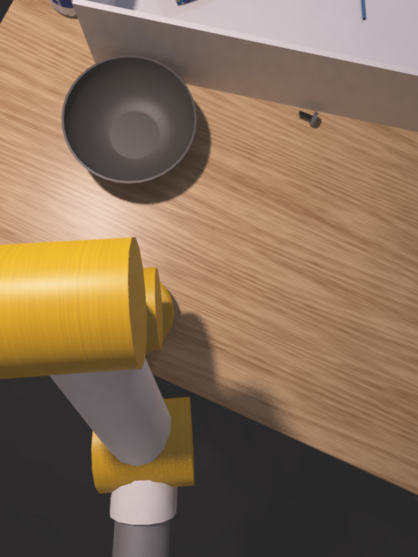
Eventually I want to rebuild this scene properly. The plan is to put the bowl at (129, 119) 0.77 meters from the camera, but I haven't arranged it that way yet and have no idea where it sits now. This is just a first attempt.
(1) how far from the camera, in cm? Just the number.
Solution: 60.2
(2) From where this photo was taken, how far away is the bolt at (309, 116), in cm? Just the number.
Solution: 60.4
